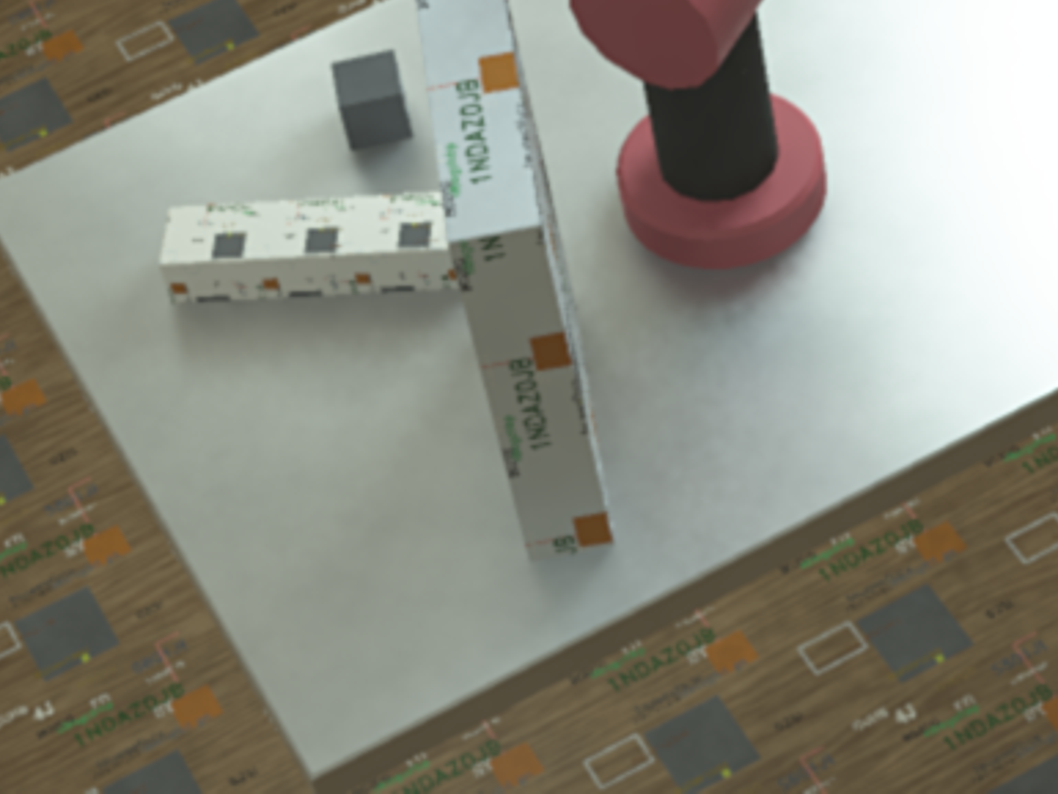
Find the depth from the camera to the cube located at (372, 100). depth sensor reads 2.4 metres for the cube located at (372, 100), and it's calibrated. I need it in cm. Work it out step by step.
Depth ≈ 240.0 cm (from the question)
Answer: 240.0 cm
